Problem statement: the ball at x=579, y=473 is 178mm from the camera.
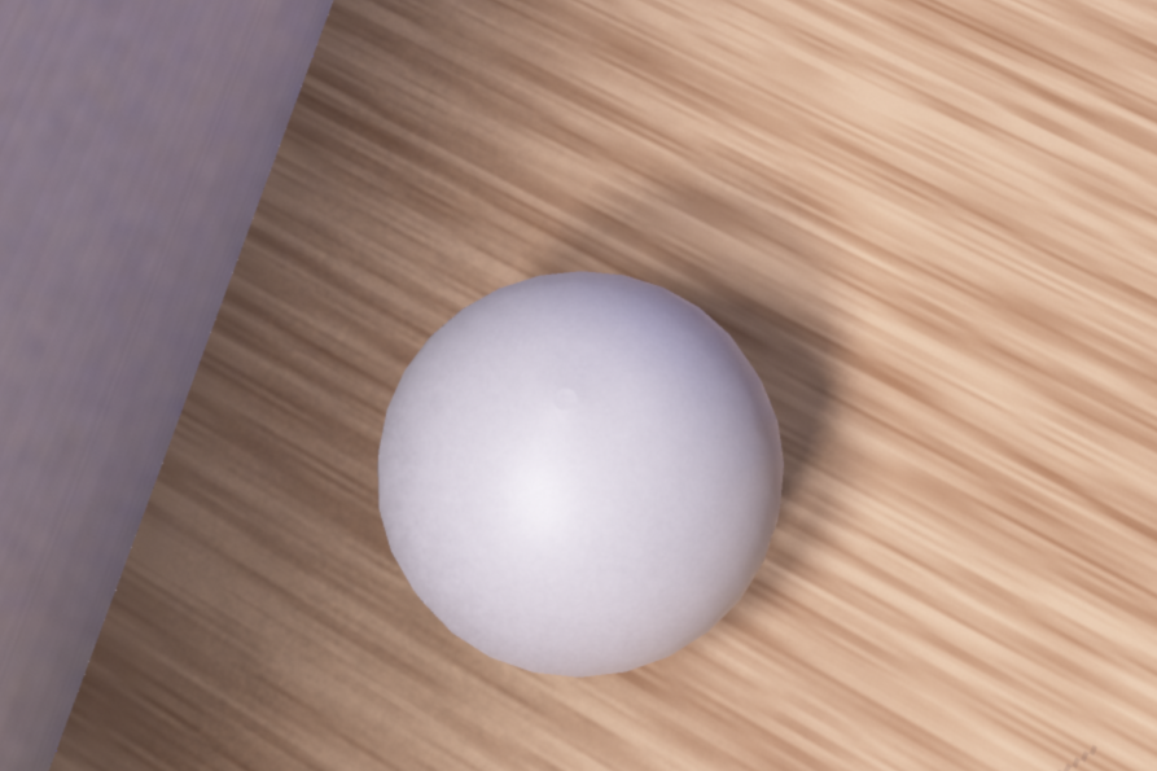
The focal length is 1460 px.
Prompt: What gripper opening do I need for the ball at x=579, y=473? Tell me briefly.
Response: 54mm

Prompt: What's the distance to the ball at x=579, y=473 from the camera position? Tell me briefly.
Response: 178mm, going by the figure you gave.

